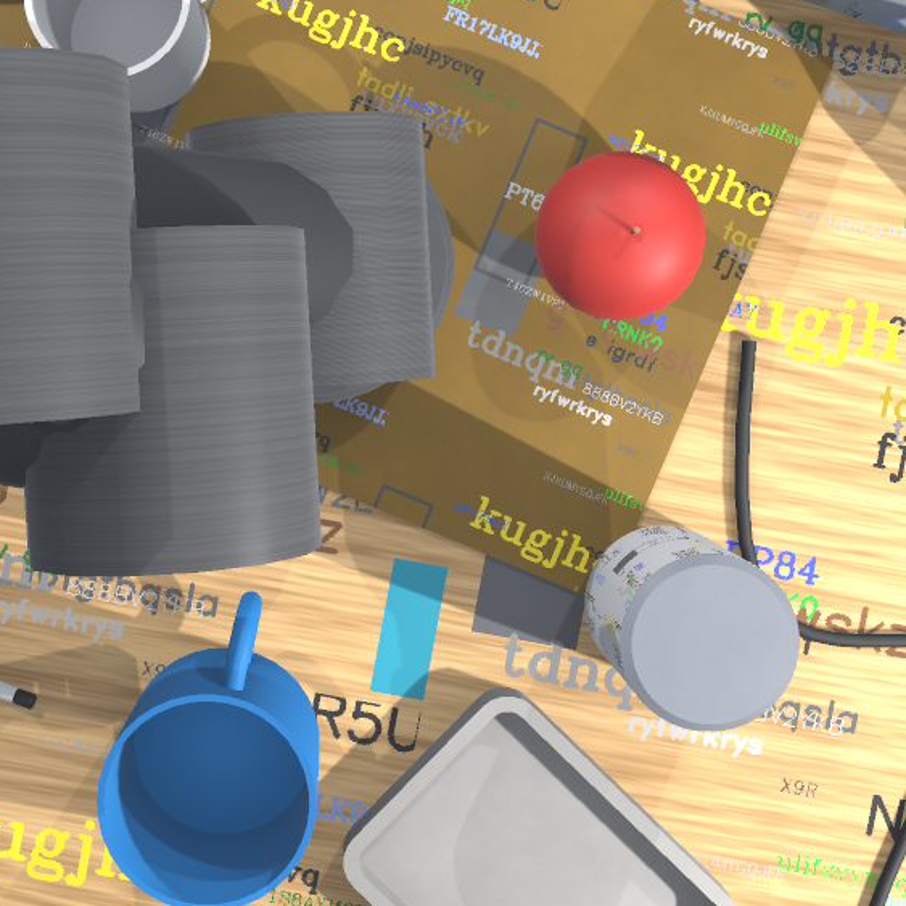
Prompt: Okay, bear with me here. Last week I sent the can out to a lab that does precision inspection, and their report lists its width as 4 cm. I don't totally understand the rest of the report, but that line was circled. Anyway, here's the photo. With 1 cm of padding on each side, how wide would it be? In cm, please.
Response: 6

